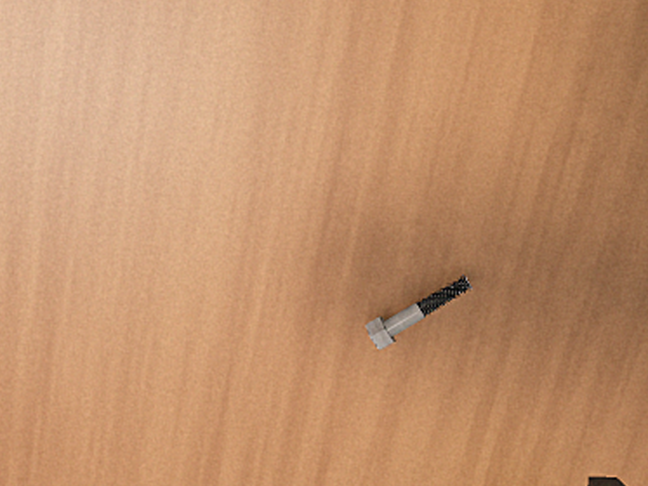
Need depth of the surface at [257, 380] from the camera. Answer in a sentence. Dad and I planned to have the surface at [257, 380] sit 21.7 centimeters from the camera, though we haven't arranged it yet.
Seen from the camera, the surface at [257, 380] lies at a depth of 19.5 centimeters.

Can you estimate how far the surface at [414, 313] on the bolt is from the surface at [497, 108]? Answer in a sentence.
The segment joining the surface at [414, 313] on the bolt and the surface at [497, 108] has a length of 5.9 centimeters.

